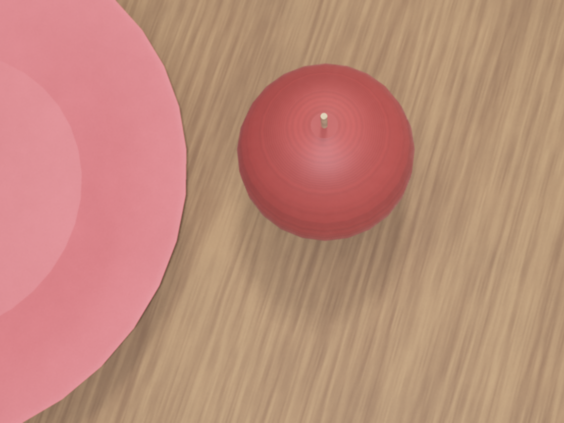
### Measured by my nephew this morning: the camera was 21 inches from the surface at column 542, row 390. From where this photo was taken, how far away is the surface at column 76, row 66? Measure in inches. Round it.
23

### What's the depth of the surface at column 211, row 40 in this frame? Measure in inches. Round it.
23

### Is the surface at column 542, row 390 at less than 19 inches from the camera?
No.

